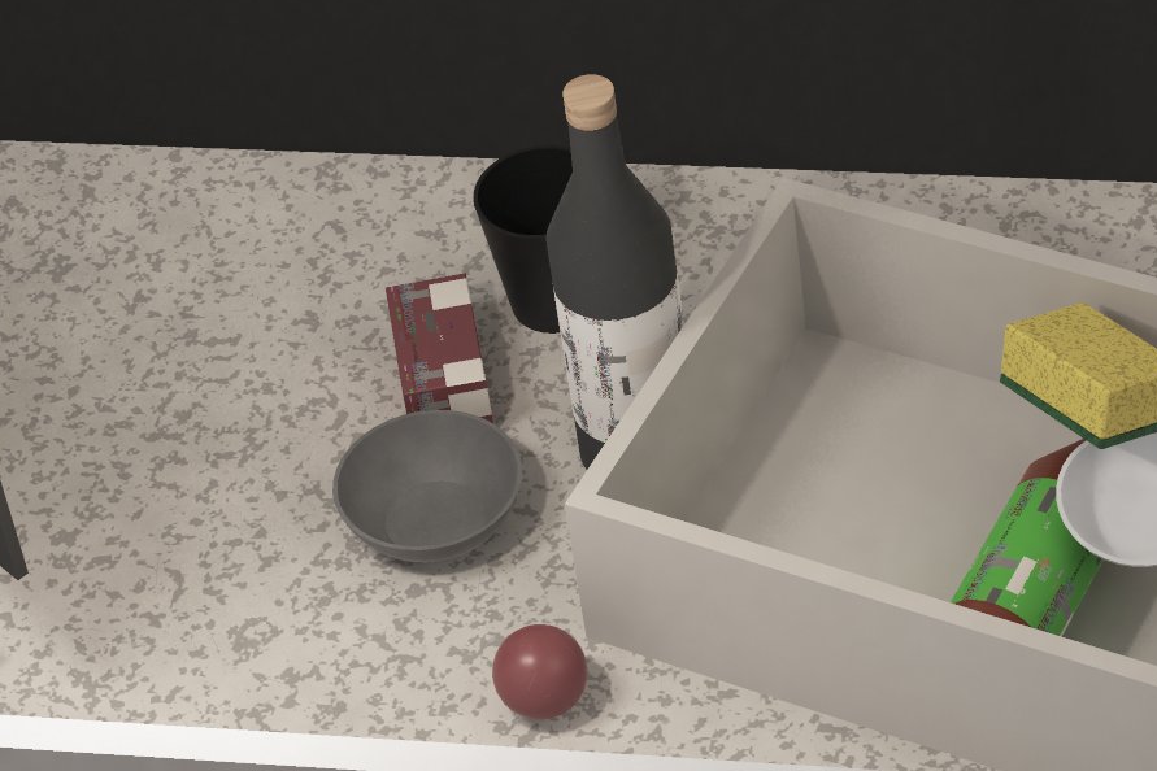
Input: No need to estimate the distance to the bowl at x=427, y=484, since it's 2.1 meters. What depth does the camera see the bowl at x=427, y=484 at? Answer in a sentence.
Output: Measured from the camera, the bowl at x=427, y=484 is 2.1 meters away.
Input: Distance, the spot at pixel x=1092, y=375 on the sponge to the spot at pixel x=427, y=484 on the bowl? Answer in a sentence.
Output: In the real scene, the spot at pixel x=1092, y=375 on the sponge and the spot at pixel x=427, y=484 on the bowl are separated by 0.35 meters, point to point.
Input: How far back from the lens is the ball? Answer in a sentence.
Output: The distance between the lens and the ball is 1.96 meters.
